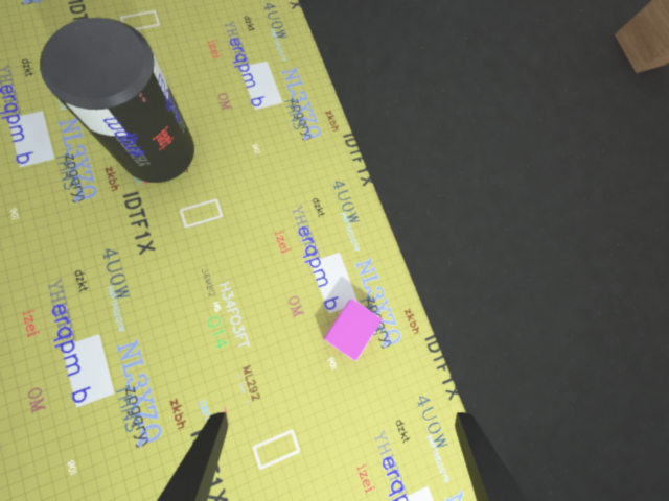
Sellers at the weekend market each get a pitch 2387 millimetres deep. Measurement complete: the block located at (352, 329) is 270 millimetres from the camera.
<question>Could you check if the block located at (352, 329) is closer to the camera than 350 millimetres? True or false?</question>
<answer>True</answer>
